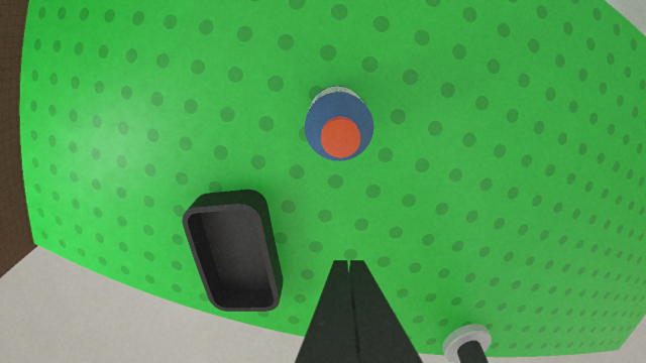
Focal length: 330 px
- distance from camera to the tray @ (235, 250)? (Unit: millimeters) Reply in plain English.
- Estimated at 439 millimetres.
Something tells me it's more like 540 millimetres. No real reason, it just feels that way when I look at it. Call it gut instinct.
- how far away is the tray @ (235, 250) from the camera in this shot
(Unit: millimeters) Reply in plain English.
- That's 439 millimetres.
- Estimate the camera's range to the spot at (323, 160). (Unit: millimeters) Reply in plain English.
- Looks like 393 millimetres.
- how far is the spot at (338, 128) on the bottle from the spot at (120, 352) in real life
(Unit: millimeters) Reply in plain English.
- About 2391 millimetres.
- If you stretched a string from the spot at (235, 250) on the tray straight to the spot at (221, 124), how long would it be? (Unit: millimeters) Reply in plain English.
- Approximately 176 millimetres.
